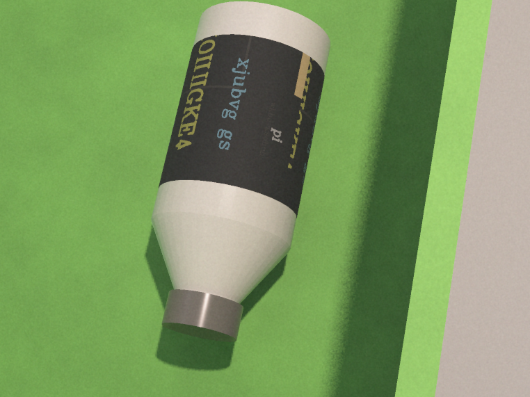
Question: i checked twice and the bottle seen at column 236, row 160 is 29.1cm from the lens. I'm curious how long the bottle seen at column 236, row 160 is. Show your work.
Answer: Distance ≈ 29.1 cm, as given
Endpoints: (196, 337), (274, 6)
Span in pixels = √((274 − 196)² + (337 − 6)²) = 340 px
Focal length ≈ 1000 px
Physical span = distance × span in pixels / focal length = 29.1 × 340 / 1000 = 9.9 cm
